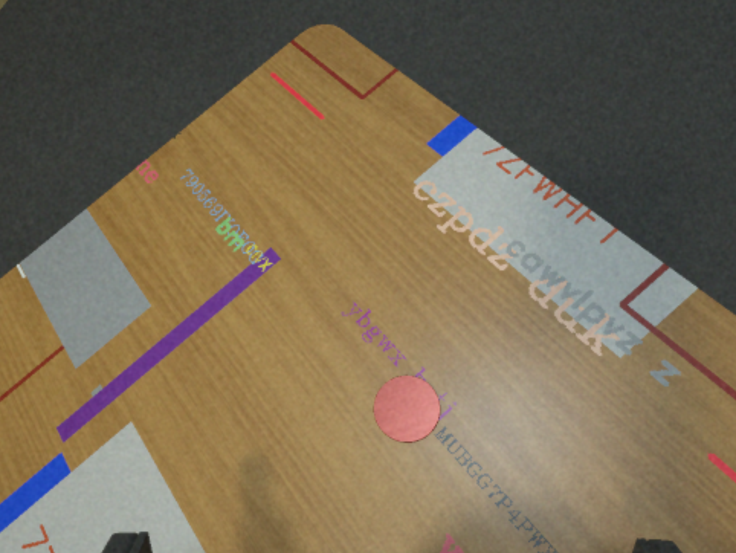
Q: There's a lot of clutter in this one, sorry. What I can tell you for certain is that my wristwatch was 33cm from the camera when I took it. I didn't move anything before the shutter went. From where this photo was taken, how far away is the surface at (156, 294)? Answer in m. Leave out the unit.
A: 0.207
